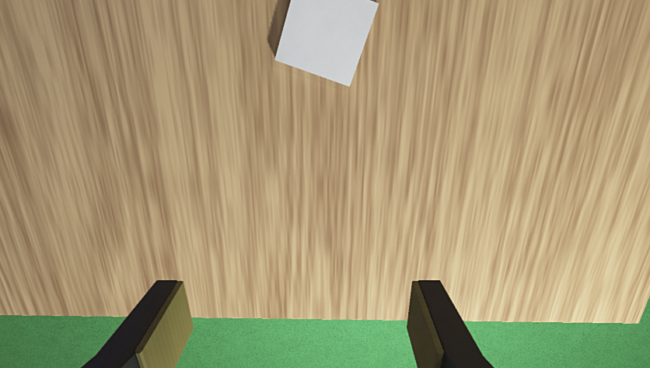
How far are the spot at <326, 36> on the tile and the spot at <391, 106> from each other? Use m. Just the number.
0.086

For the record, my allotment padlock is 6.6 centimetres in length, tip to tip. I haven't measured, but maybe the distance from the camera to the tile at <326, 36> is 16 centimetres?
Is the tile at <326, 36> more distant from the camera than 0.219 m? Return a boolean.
true

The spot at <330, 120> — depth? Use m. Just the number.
0.318

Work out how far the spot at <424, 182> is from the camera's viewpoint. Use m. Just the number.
0.338

